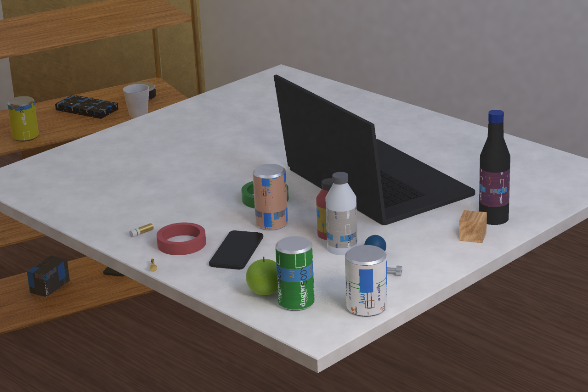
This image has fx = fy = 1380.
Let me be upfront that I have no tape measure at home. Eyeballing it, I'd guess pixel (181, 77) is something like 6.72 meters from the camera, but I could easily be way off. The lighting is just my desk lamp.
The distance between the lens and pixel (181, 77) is 4.9 meters.
